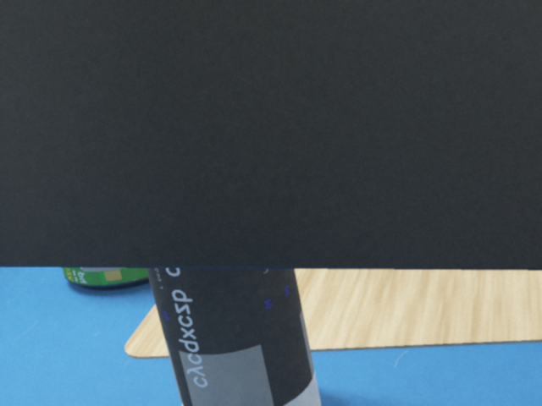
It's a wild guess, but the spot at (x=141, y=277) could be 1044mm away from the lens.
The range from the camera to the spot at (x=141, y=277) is 436mm.
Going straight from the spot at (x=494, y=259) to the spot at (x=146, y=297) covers 283mm.
